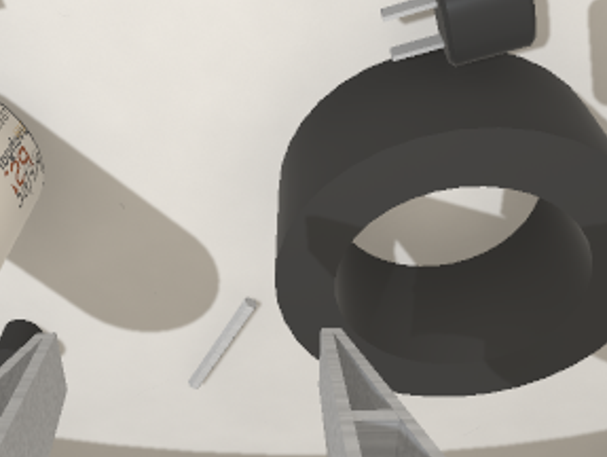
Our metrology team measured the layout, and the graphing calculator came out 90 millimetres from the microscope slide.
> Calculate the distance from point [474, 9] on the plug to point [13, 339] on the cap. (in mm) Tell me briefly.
That's roughly 230 millimetres.
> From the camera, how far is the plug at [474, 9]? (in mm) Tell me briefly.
The plug at [474, 9] sits about 171 millimetres away.
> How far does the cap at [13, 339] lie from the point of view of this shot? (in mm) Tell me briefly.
It's roughly 278 millimetres from the lens.
